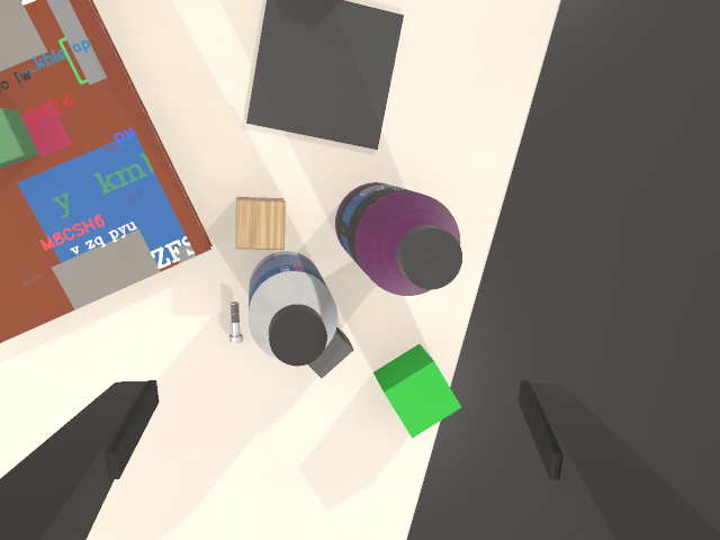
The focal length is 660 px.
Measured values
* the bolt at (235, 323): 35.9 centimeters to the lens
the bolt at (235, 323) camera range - 35.9 centimeters.
